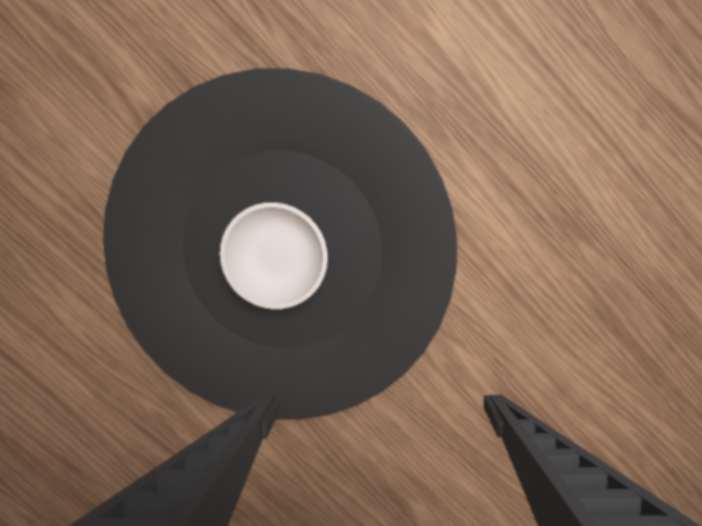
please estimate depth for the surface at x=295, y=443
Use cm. About 42.6 cm.
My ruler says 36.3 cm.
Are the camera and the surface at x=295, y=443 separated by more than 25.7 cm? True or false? True.
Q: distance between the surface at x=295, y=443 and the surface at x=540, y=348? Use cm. About 18.3 cm.
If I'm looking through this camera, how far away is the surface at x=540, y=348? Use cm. About 33.6 cm.
